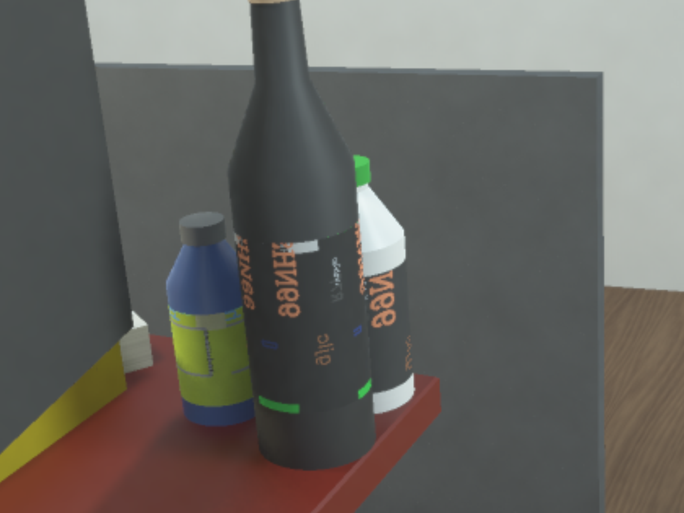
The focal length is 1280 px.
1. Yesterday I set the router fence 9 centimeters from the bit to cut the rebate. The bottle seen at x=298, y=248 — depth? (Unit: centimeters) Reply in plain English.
Seen from the camera, the bottle seen at x=298, y=248 lies at a depth of 74.1 centimeters.
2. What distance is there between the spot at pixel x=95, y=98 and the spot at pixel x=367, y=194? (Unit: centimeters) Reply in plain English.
Measured in 3D, the distance from the spot at pixel x=95, y=98 to the spot at pixel x=367, y=194 is 18.5 centimeters.
